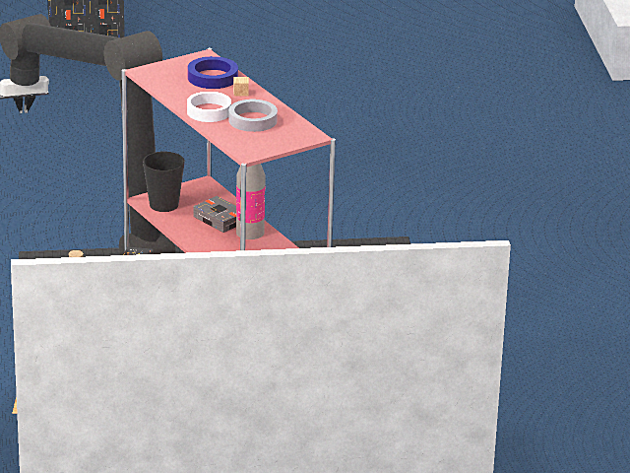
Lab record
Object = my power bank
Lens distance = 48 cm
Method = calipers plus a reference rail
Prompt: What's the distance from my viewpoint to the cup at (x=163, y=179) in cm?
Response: 513

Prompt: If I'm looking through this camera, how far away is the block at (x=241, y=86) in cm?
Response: 497

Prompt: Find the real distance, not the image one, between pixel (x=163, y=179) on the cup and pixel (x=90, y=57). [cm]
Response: 41

